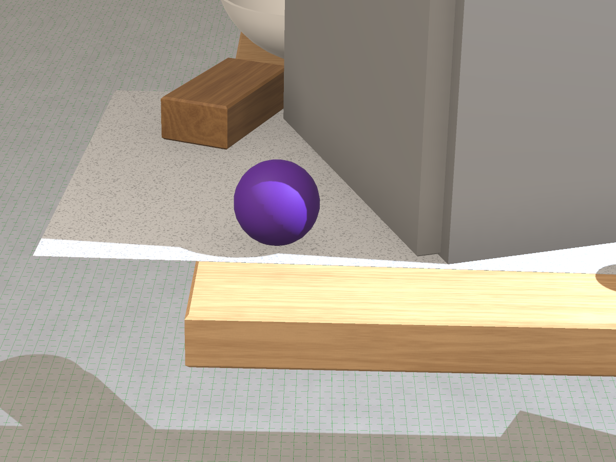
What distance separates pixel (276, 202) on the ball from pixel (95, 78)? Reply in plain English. I'd say 3.035m.
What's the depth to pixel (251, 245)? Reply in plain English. Close to 0.804m.
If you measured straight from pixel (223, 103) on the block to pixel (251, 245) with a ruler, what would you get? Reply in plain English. Around 0.159m.
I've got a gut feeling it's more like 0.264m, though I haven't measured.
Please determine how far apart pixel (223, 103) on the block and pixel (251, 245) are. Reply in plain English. Around 0.159m.
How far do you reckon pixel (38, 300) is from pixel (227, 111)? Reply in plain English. Around 1.711m, point to point.
